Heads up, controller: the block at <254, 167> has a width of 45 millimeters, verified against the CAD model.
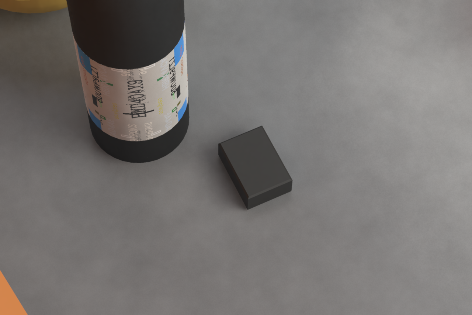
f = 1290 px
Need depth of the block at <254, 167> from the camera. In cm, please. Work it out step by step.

True size = 4.5 cm, as given
Opposite edges: (231, 179), (278, 154)
Size in the image = √((278 − 231)² + (179 − 154)²) = 53 px
Distance from the camera = focal length × true size / size in the image = 1290 × 4.5 / 53 = 109.5 cm
